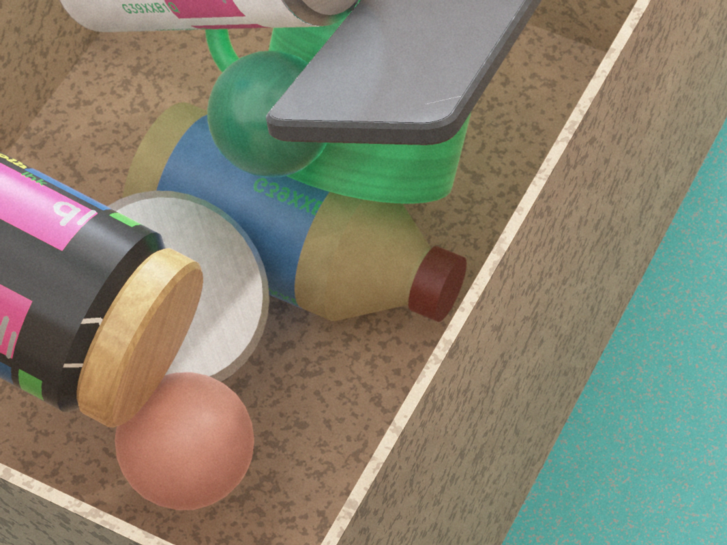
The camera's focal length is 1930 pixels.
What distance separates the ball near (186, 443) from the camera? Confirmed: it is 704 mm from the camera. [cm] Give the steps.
Depth = 70.4 cm (given)
Answer: 70.4 cm
